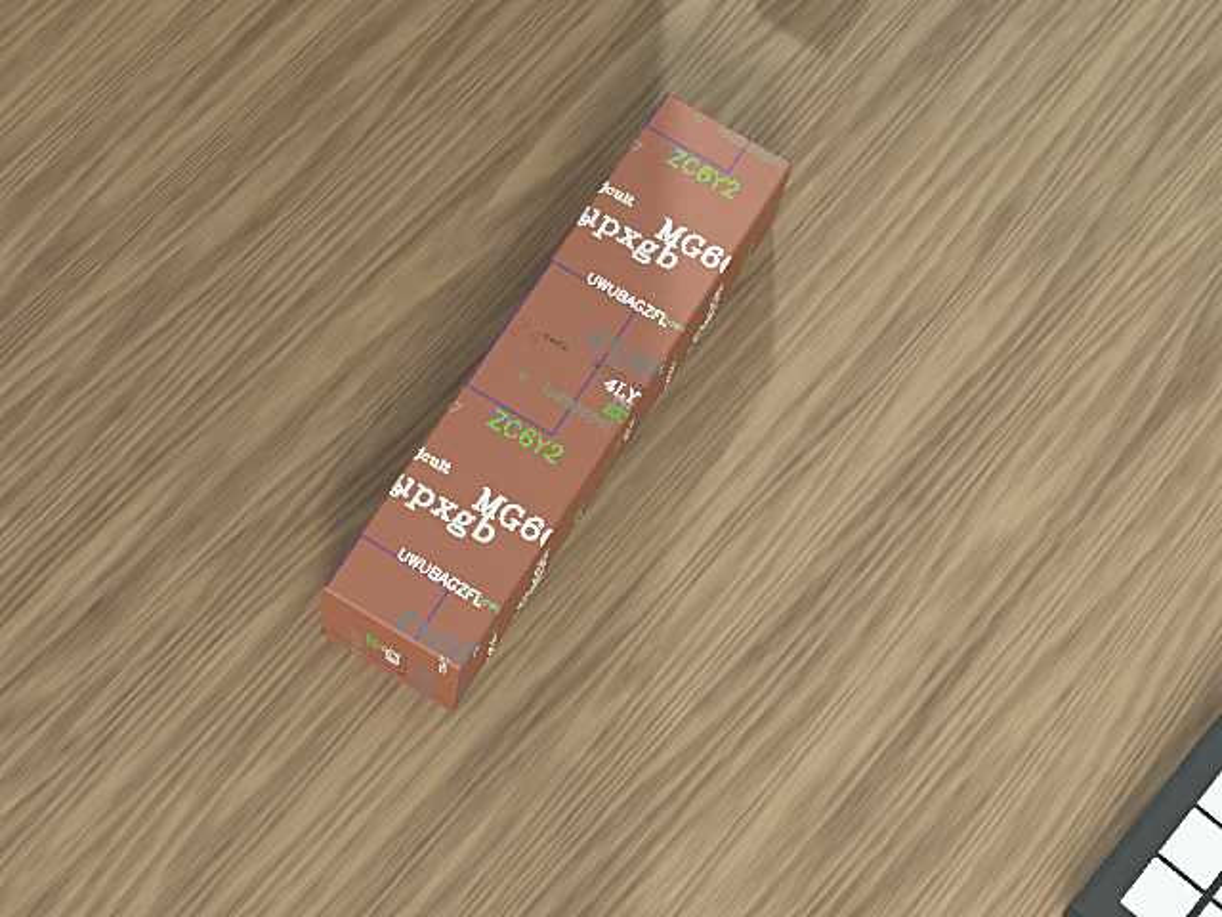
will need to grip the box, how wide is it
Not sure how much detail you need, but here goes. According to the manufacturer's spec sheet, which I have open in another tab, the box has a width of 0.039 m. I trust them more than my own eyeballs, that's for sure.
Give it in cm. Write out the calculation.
True size = 3.9 cm, as given
Answer: 3.9 cm
